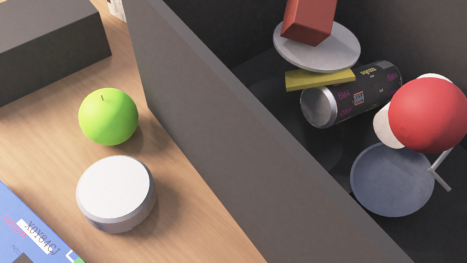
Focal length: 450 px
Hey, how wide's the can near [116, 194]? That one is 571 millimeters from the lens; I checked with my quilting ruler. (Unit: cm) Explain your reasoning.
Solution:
Depth = 57.1 cm (given)
Opposite edges: (81, 211), (152, 176)
Size in pixels = √((152 − 81)² + (211 − 176)²) = 79 px
True size = depth × size in pixels ÷ focal length = 57.1 × 79 ÷ 450 = 10.0 cm
